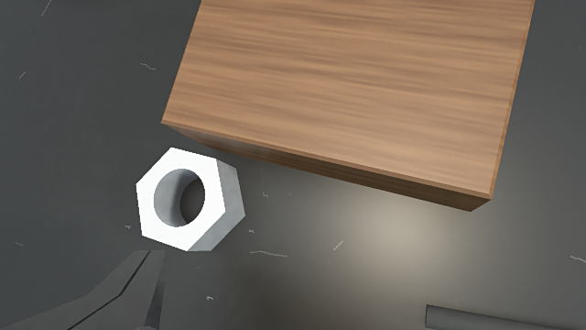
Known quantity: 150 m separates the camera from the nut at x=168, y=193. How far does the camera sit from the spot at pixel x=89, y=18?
188 mm

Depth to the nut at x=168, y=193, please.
150 m can't be right. It looks like about 146 mm.

